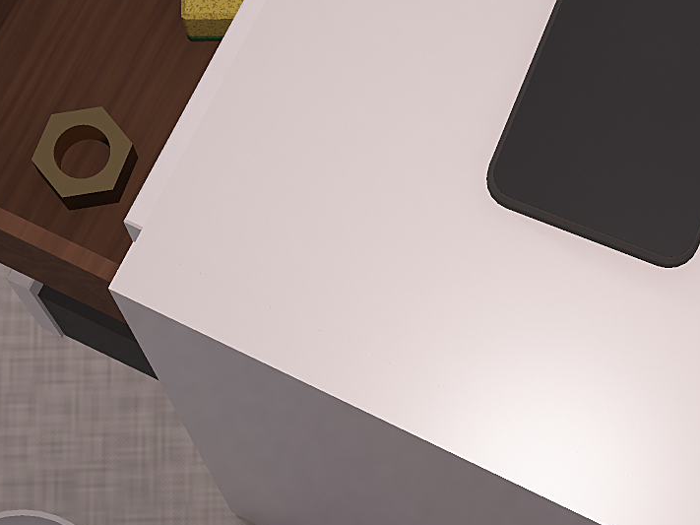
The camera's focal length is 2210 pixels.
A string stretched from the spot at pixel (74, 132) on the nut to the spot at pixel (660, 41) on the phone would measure 32.8 cm.
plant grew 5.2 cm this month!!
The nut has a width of 3.9 cm.
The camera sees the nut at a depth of 97.1 cm.
